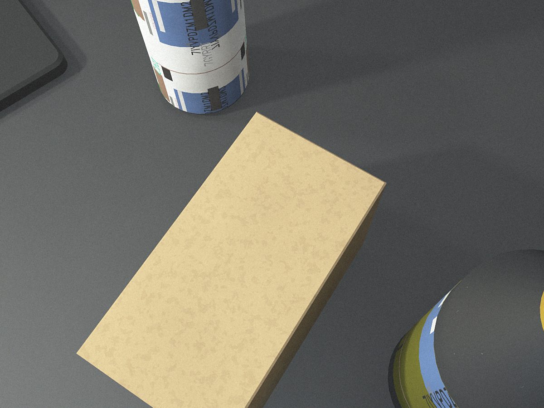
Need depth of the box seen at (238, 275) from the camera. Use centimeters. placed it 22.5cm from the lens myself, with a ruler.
22.5 cm
